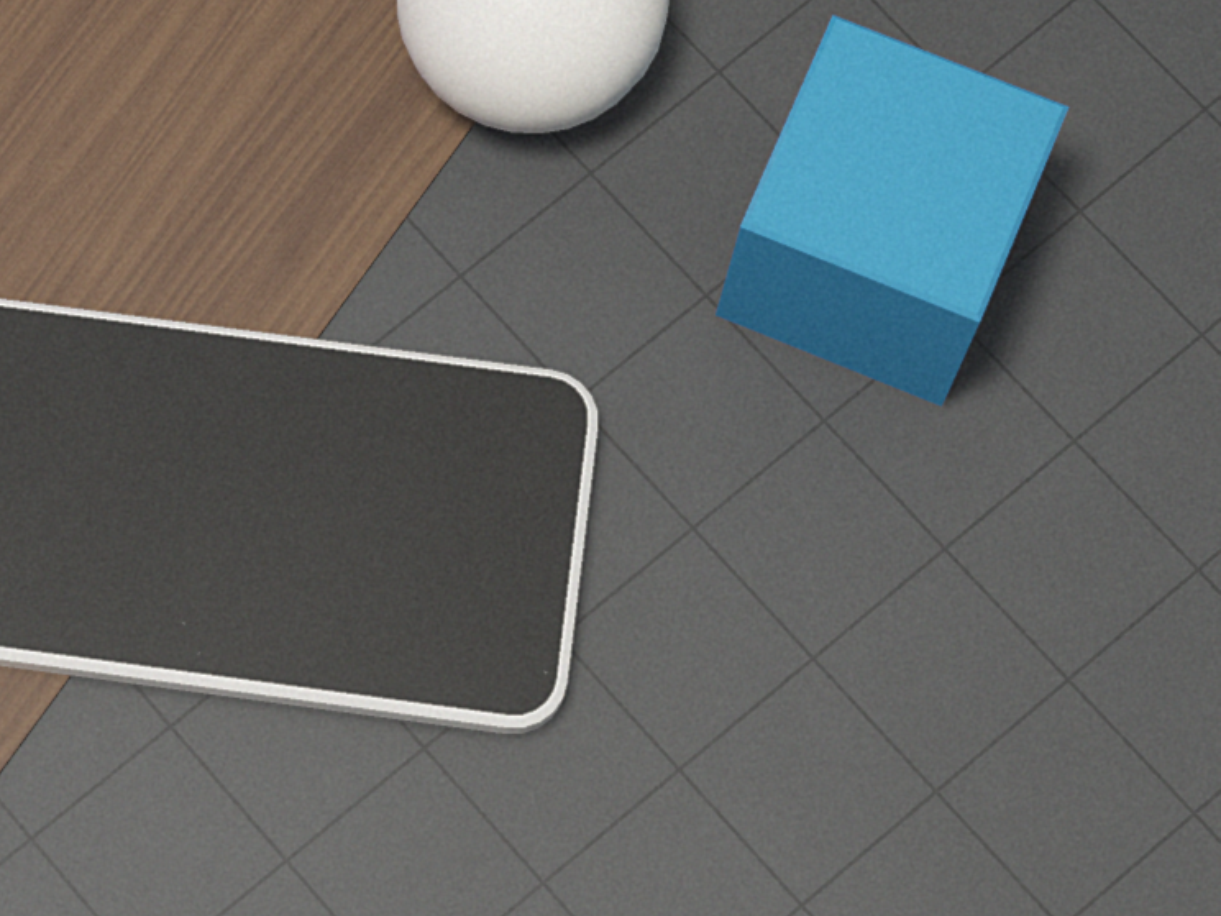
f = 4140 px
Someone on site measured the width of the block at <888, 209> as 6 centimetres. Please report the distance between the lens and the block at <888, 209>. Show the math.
True size = 6.0 cm (your figure)
Opposite edges: (769, 160), (1004, 257)
Size in the image = √((1004 − 769)² + (257 − 160)²) = 254 px
Depth = focal length × true size ÷ size in the image = 4140 × 6.0 ÷ 254 = 97.8 cm
